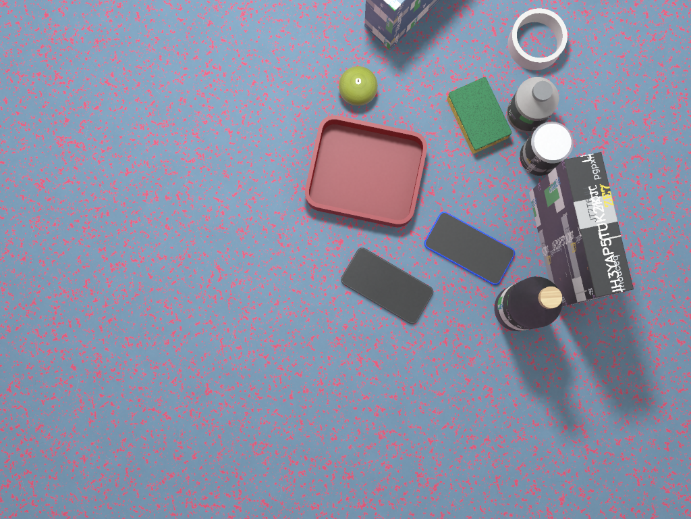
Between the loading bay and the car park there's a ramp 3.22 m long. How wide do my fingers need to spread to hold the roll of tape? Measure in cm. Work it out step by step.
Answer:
Distance ~ 177.6 cm
Edge pixels: (513, 27), (562, 51)
Apparent size = sqrt((562 - 513)**2 + (51 - 27)**2) = 55 px
Focal length ~ 1080 px
Actual size = distance * apparent size / focal length = 177.6 * 55 / 1080 = 9.0 cm
